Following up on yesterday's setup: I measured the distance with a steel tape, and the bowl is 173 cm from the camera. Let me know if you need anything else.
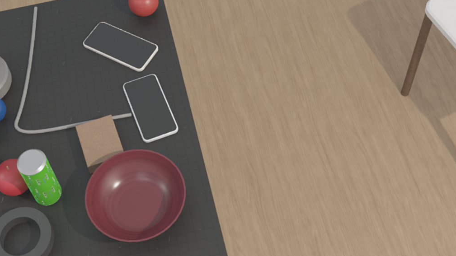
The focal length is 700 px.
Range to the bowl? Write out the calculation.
Distance from the camera: about 173.0 cm, as given
So the depth is 173.0 cm.
